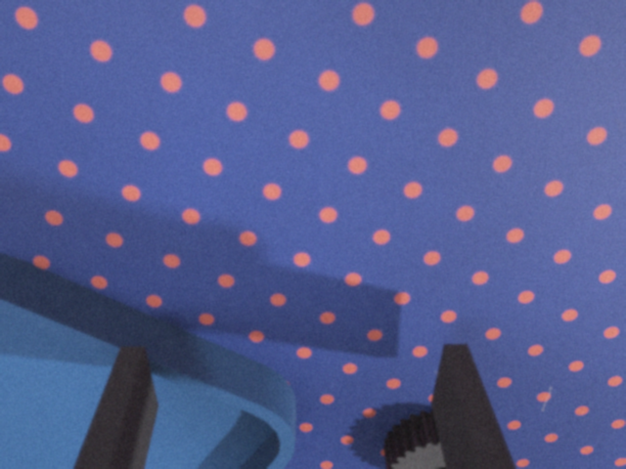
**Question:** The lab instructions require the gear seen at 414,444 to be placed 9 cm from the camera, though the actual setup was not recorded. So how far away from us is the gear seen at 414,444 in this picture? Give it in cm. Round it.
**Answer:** The gear seen at 414,444 sits about 15 cm away.

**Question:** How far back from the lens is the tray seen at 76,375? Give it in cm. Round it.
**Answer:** Maybe 14 cm.

